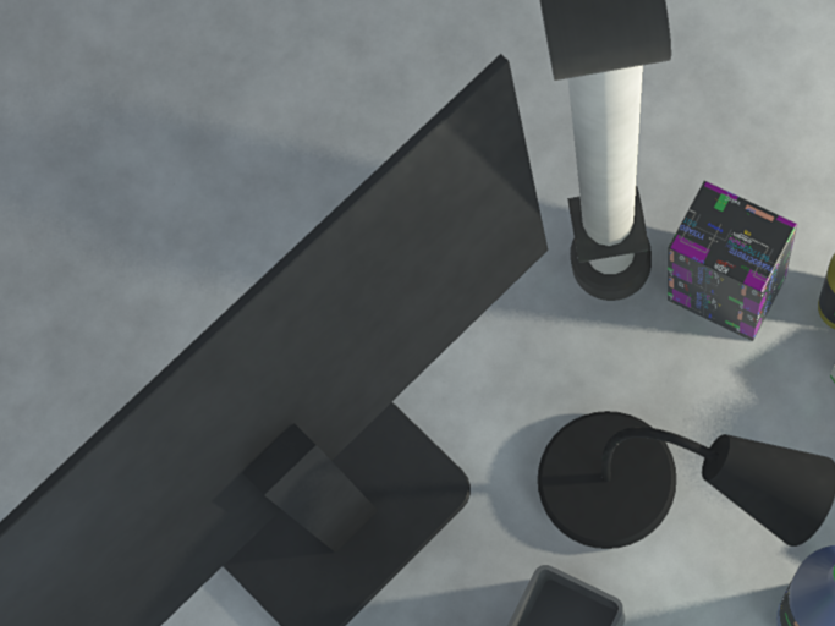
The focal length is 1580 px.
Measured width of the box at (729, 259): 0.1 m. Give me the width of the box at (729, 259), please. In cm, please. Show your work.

Real size = 10.0 cm (from the question)
So the width is 10.0 cm.
